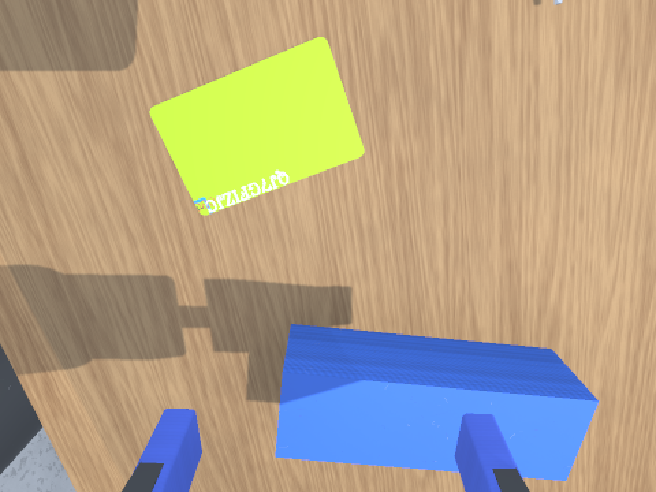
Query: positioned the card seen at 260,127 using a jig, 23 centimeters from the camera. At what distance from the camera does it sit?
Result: No need to estimate: it's 23 centimeters.
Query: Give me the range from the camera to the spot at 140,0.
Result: The camera is 21 centimeters from the spot at 140,0.
